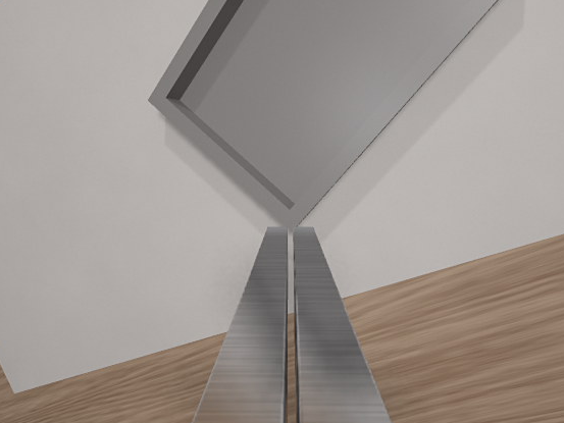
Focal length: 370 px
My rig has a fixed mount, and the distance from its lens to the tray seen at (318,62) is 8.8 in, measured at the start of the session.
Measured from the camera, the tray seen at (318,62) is 8.8 in away.
